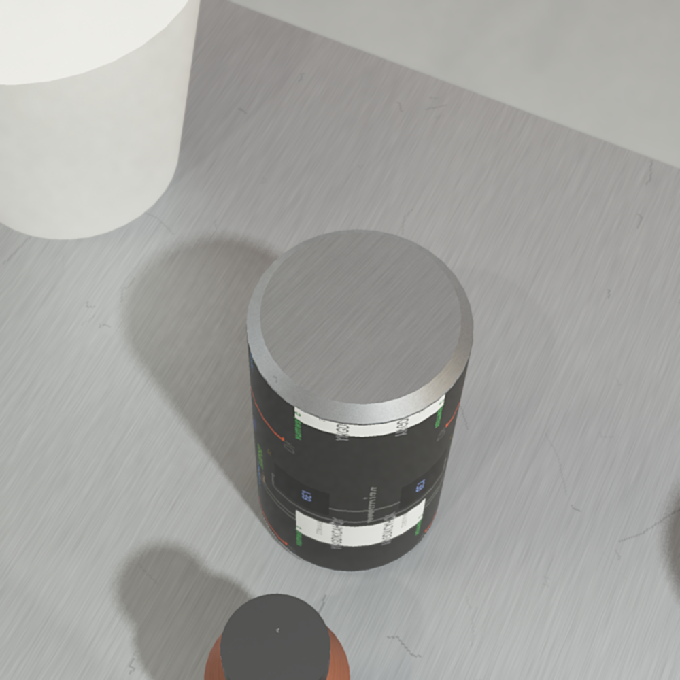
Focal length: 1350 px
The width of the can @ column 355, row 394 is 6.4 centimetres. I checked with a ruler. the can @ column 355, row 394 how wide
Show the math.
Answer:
Real size = 6.4 cm, as given
So the width is 6.4 cm.
